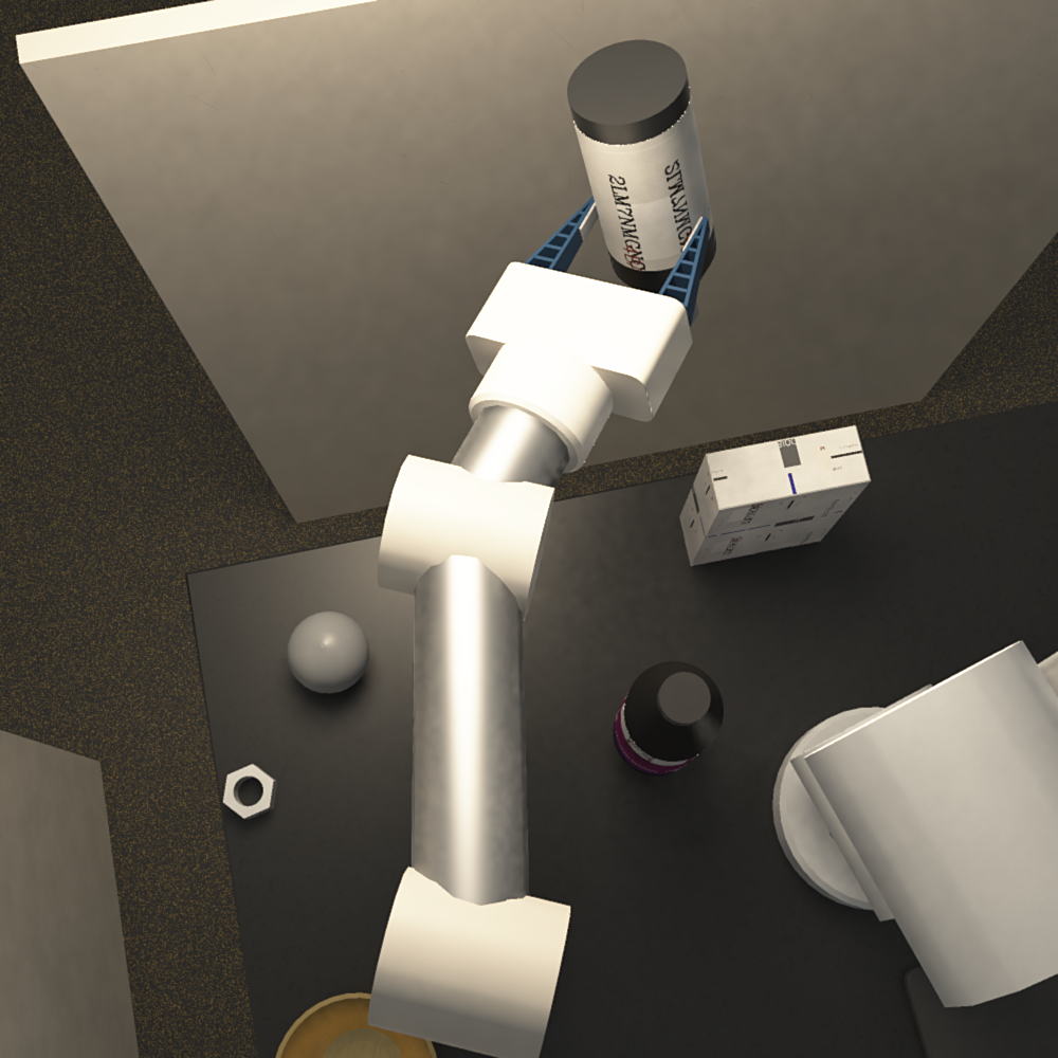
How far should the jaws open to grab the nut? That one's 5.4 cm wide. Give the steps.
Actual size = 5.4 cm (as stated)
No estimate is needed, so the answer is 5.4 cm.
